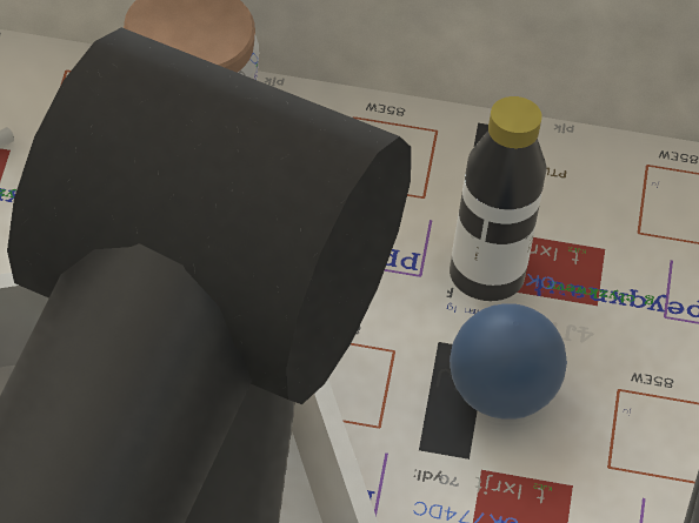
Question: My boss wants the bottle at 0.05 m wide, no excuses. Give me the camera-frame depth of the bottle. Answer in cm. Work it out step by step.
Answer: Physical size ≈ 4.6 cm
Opposite edges: (463, 192), (539, 205)
Size in the image = √((539 − 463)² + (205 − 192)²) = 77 px
Focal length ≈ 2850 px
Distance from the camera = focal length × physical size ÷ size in the image = 2850 × 4.6 ÷ 77 = 170.3 cm
